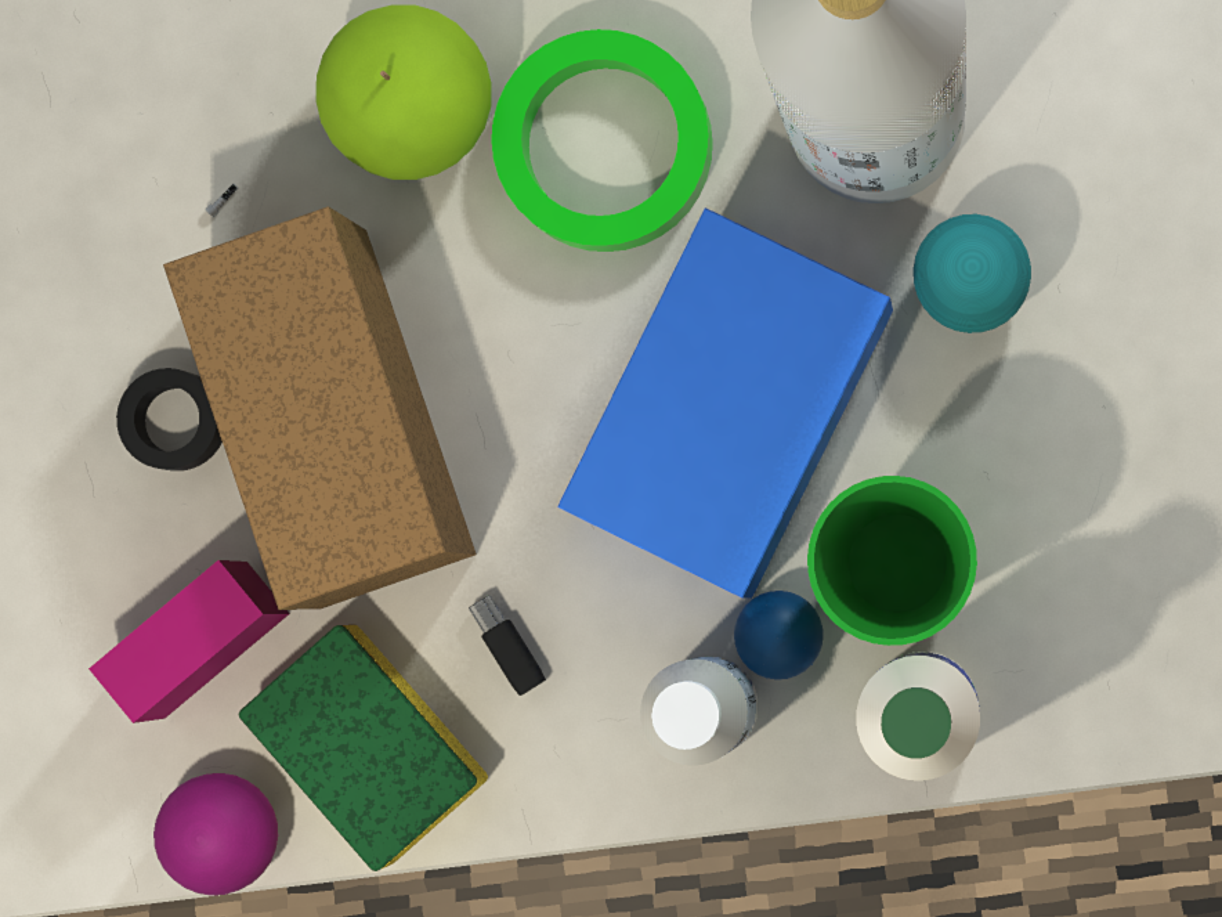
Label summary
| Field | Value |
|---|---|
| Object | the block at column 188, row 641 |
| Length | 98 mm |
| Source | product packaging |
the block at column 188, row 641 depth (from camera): 1461 mm.
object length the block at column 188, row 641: 98 mm.
